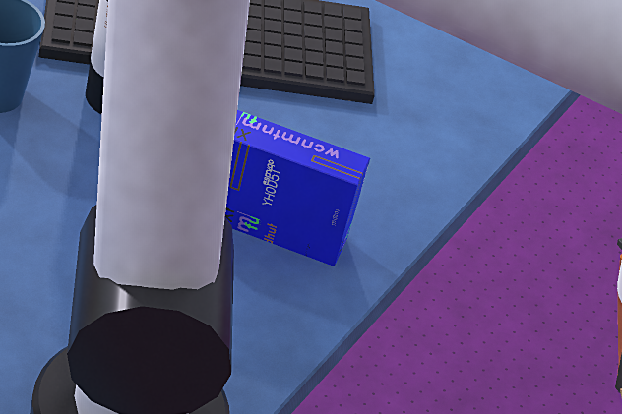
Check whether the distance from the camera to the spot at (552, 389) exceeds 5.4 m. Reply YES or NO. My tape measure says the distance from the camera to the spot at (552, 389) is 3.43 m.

NO

